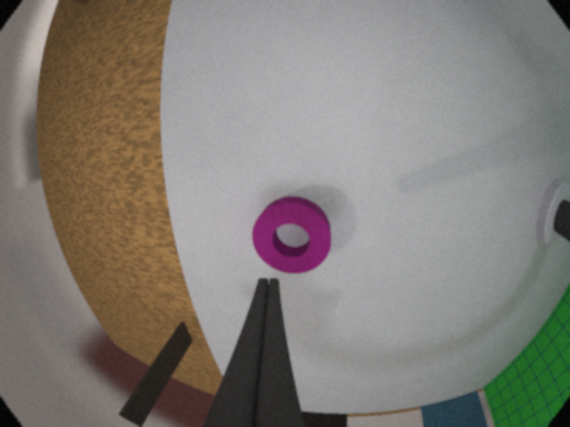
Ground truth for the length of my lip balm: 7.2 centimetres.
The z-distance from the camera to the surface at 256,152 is 17.2 centimetres.
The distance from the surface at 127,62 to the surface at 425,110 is 188.7 centimetres.
